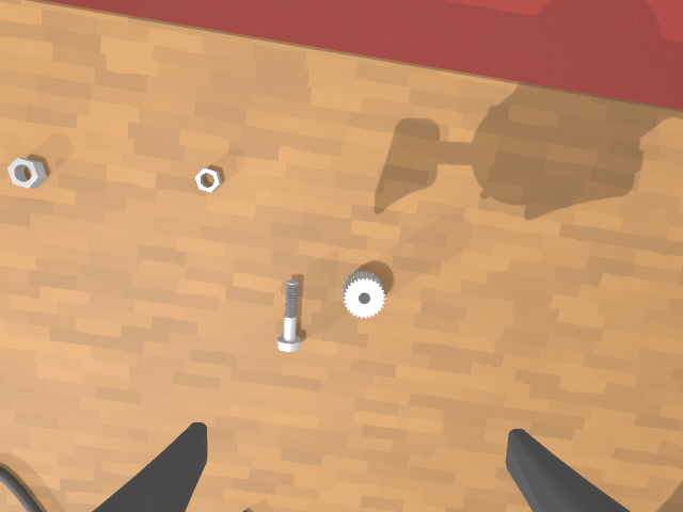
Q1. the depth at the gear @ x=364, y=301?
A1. 27 cm.

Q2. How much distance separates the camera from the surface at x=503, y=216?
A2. 27.7 cm.

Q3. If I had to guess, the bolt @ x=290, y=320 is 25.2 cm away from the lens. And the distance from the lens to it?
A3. 27.7 cm.

